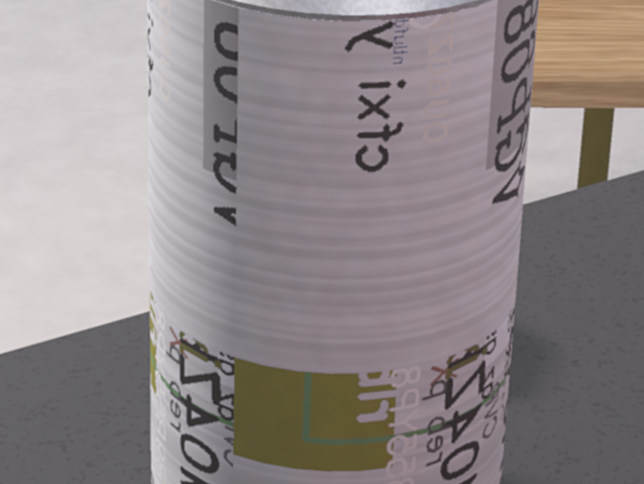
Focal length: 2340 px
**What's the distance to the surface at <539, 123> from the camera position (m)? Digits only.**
2.741

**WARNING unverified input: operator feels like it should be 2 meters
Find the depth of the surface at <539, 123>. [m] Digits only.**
2.741

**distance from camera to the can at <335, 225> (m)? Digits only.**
0.381

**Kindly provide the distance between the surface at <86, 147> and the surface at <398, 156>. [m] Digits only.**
2.296

